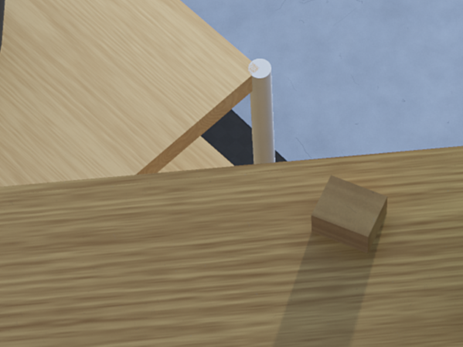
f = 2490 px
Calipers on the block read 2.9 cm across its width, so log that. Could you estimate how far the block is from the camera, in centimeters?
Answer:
106.2 cm
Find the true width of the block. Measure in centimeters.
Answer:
2.9 cm
